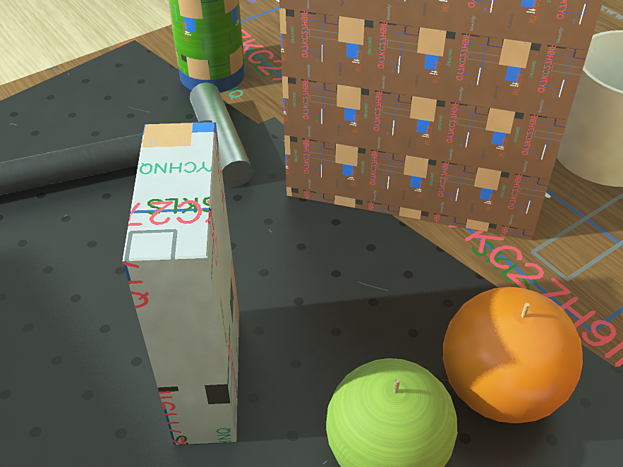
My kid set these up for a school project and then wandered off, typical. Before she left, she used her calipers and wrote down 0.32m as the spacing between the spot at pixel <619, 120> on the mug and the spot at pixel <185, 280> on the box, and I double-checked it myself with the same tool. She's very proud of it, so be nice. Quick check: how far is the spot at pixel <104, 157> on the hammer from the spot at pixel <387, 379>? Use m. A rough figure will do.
0.27m
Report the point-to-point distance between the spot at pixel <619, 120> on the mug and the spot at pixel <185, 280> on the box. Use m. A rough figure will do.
0.32m
